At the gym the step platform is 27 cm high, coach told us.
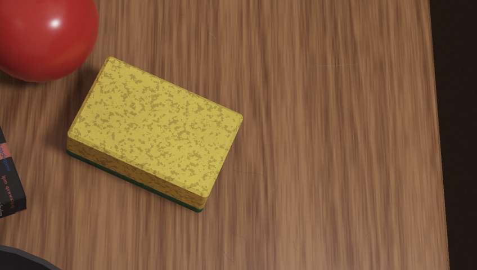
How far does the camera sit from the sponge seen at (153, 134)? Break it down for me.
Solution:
Actual size ≈ 8.7 cm
Edges: (83, 102), (222, 165)
Size in pixels = √((222 - 83)² + (165 - 102)²) = 153 px
Focal length ≈ 1110 px
Distance from the camera = focal length × actual size / size in pixels = 1110 × 8.7 / 153 = 63.1 cm
